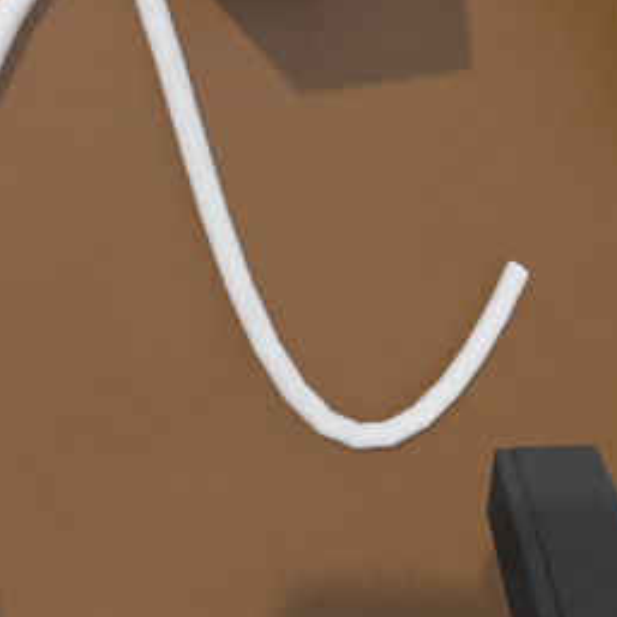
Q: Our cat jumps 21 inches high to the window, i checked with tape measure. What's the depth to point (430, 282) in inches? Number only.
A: 7.3
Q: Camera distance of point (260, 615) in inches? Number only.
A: 7.2
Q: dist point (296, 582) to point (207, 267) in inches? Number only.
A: 2.4
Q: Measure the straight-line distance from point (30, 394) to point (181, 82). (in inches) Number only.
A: 2.2
